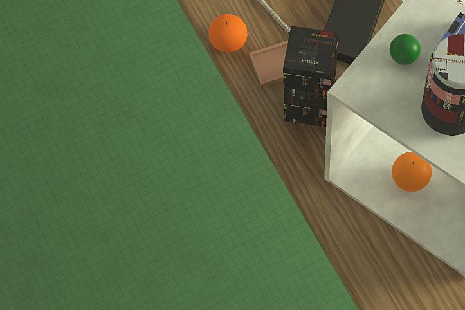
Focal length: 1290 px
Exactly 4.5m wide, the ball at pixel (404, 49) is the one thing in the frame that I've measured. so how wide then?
That 4.5m doesn't fit this picture. I'd estimate 0.04m.
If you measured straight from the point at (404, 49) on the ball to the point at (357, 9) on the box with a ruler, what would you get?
about 0.41m
